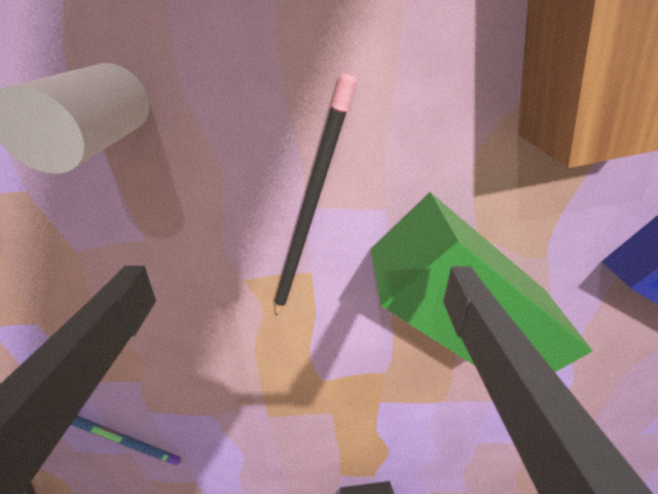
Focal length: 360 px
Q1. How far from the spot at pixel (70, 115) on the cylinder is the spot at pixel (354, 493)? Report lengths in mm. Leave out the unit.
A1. 384

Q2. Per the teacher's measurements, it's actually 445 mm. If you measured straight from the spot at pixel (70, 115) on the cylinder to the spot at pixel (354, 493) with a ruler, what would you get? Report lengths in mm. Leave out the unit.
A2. 445

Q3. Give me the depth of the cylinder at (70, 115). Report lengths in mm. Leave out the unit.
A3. 127

